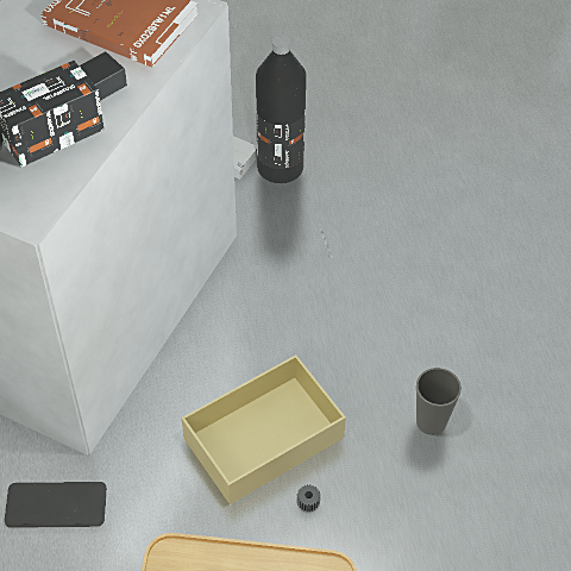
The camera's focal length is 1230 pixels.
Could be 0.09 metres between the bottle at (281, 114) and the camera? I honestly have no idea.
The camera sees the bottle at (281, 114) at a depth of 2.14 metres.
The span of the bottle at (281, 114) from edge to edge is 0.09 metres.
